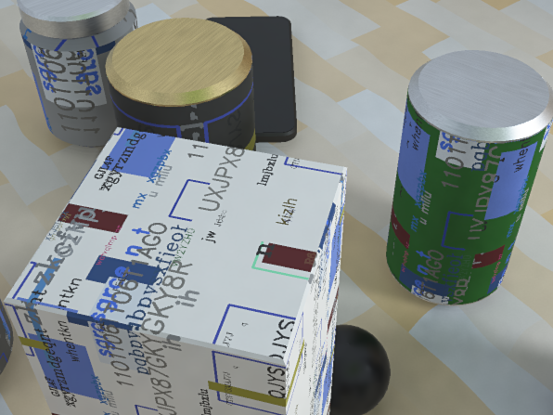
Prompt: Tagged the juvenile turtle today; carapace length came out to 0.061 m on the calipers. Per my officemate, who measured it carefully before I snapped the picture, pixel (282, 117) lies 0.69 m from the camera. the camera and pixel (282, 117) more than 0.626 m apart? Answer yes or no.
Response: Yes

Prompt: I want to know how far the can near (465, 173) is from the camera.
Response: 0.459 m

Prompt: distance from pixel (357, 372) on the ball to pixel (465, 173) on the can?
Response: 0.135 m

